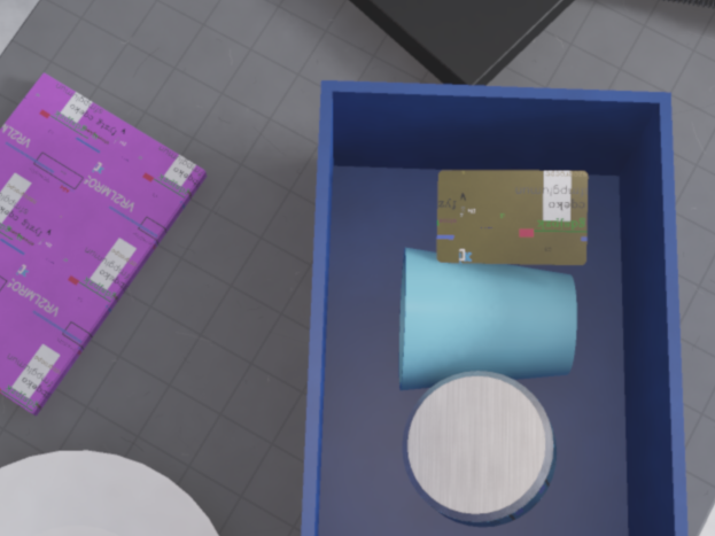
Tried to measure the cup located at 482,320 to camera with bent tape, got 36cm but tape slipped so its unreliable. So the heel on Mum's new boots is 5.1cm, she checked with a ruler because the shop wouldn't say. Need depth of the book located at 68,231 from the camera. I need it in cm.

85.9cm

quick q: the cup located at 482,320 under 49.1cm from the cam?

no

